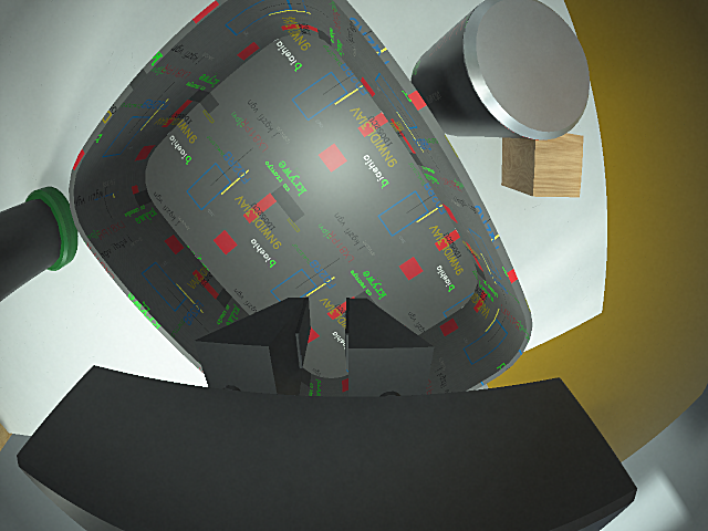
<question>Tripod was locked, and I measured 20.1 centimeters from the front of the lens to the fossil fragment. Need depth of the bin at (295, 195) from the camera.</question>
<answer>22.4 centimeters</answer>
